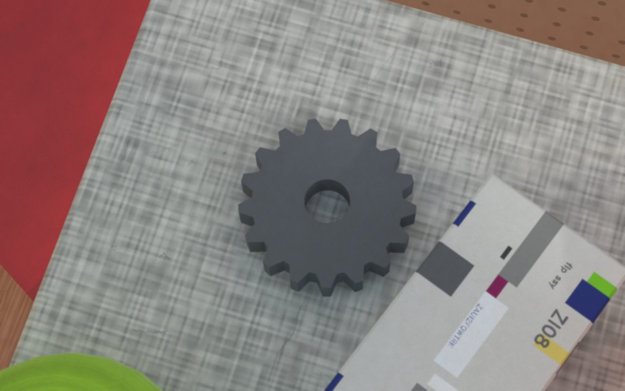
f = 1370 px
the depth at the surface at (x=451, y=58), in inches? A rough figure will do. About 16in
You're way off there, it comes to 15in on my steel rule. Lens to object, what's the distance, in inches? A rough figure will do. 15in
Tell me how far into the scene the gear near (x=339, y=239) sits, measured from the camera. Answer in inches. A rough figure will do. About 14in
